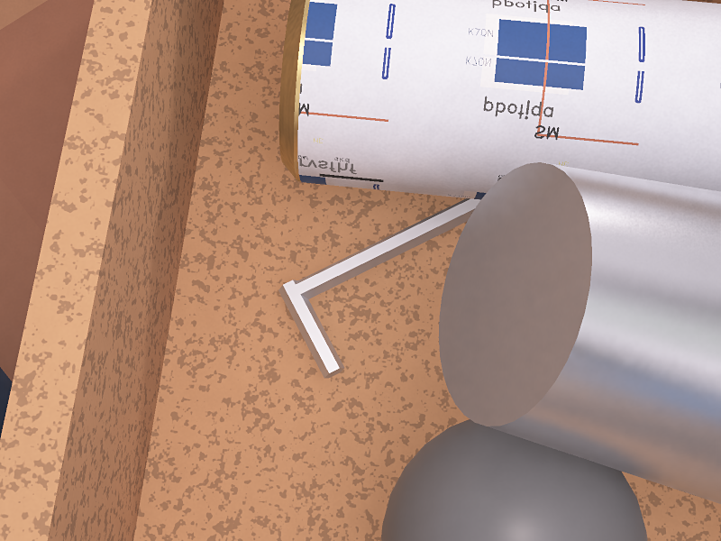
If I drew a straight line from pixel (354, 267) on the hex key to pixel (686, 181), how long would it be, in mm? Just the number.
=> 85
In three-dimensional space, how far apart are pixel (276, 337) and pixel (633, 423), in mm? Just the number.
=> 113
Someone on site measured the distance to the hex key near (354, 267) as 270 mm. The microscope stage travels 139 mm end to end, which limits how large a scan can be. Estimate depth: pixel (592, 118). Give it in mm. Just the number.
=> 235
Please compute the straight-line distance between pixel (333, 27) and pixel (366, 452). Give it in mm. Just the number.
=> 102
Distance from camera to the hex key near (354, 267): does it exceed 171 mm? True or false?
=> True
